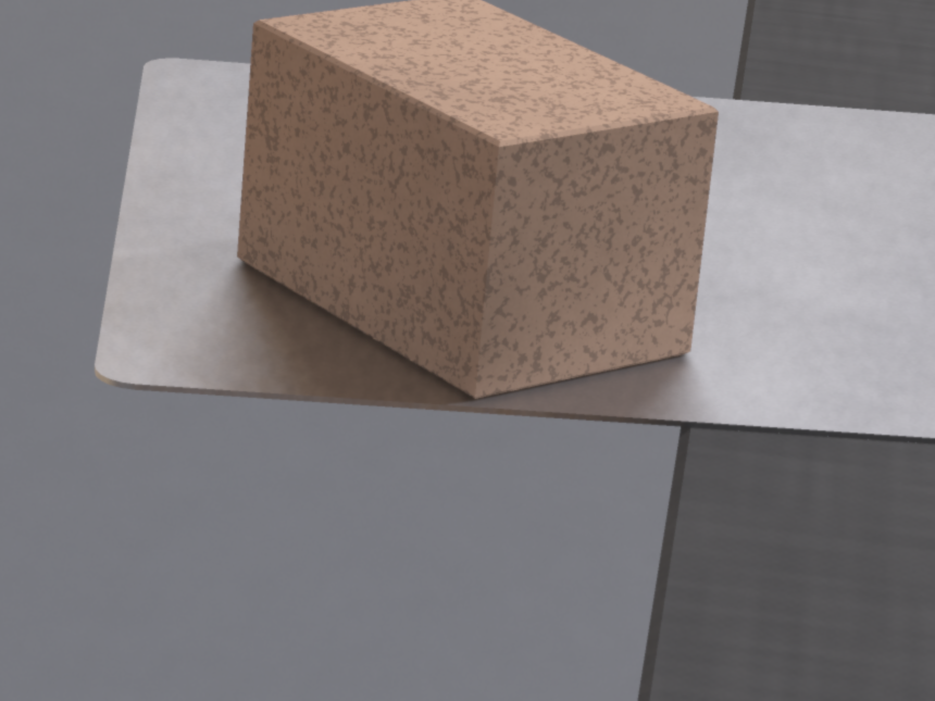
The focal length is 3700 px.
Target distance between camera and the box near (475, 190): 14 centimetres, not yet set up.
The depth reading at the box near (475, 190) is 68 centimetres.
